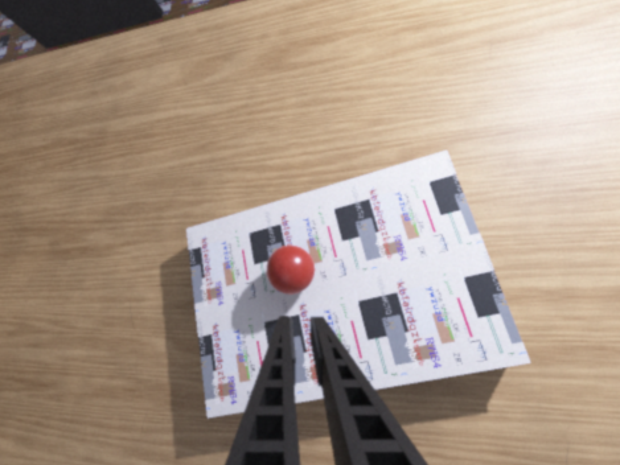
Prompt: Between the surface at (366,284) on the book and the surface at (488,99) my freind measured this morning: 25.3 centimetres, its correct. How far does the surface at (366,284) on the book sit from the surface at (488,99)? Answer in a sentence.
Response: I'll go with the given 25.3 centimetres.

